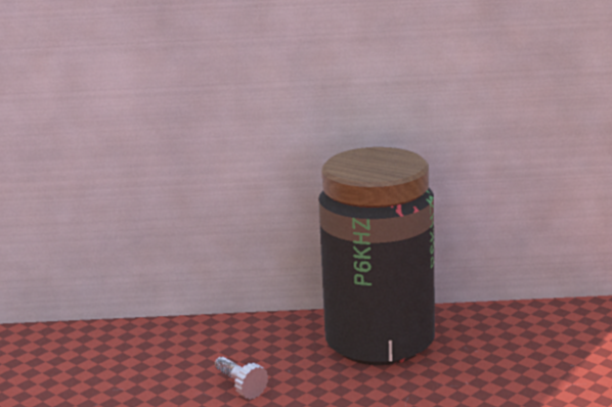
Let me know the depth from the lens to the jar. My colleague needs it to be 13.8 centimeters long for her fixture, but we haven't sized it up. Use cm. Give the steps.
Physical span ≈ 12.5 cm
Edges: (375, 147), (378, 364)
Apparent span = sqrt((378 - 375)^2 + (364 - 147)^2) = 217 px
Focal length ≈ 1180 px
Depth = focal length * physical span / apparent span = 1180 * 12.5 / 217 = 68.0 cm
